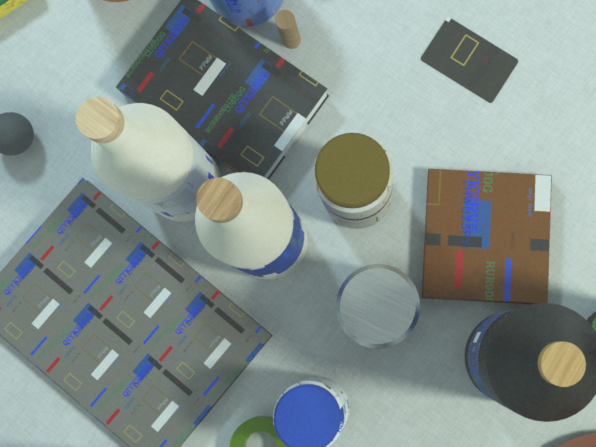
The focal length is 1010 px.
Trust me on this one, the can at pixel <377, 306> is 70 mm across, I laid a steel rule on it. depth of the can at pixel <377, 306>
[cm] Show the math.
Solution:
Real size = 7.0 cm (given)
Endpoints: (336, 306), (419, 306)
Apparent size = 419 - 336 = 83 px
Distance from the camera = focal length × real size / apparent size = 1010 × 7.0 / 83 = 85.2 cm
